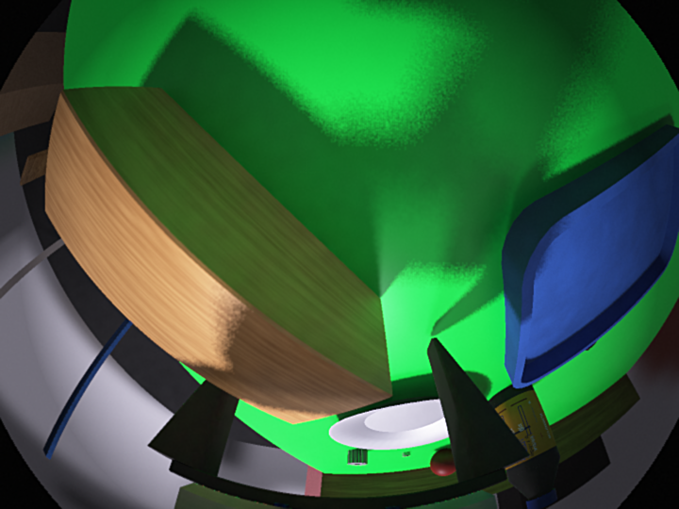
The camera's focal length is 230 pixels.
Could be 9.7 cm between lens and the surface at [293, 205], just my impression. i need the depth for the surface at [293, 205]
9.3 cm
